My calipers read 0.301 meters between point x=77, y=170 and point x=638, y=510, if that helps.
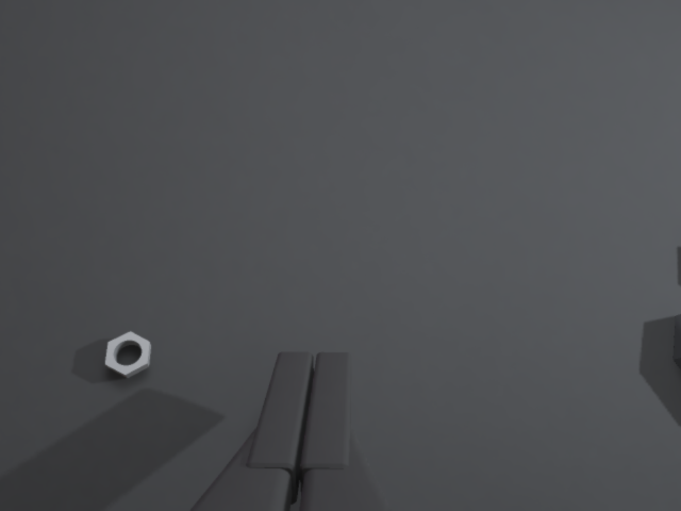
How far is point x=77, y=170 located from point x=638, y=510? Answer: 0.301 meters.
